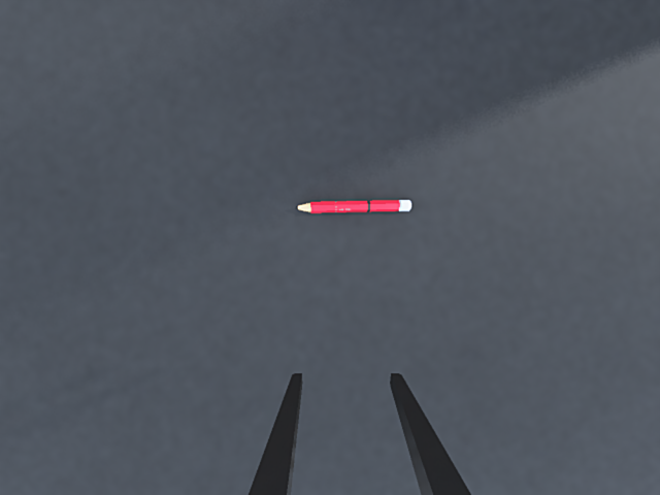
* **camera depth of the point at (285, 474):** 7 cm
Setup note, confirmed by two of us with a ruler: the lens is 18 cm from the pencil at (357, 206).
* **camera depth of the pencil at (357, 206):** 18 cm
